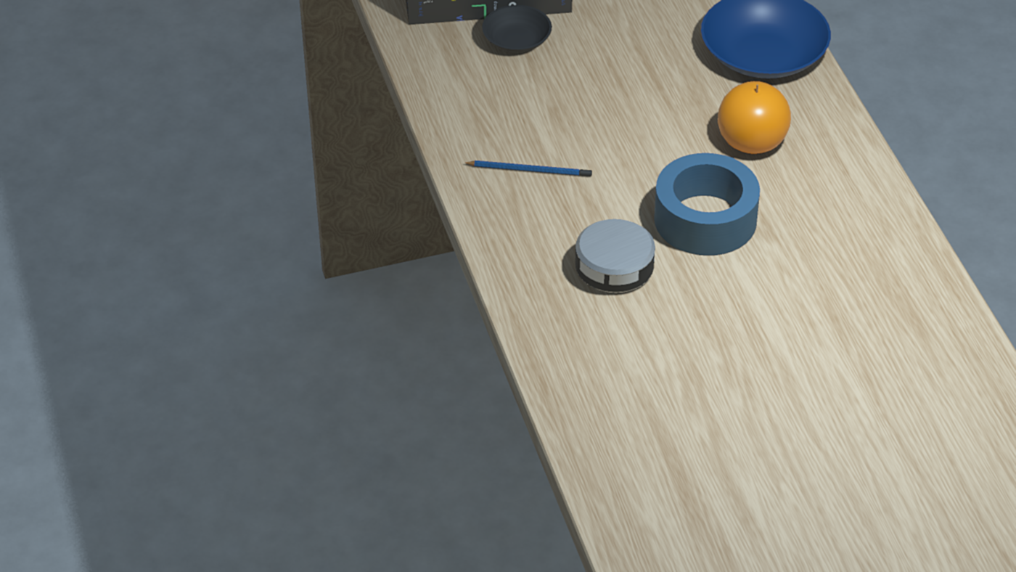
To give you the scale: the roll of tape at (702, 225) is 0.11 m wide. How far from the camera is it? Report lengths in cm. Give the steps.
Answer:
Physical size ≈ 11.0 cm (your figure)
Endpoints: (655, 200), (757, 208)
Apparent size = √((757 − 655)² + (208 − 200)²) = 102 px
Focal length ≈ 2360 px
Distance = focal length × physical size ÷ apparent size = 2360 × 11.0 ÷ 102 = 254.5 cm
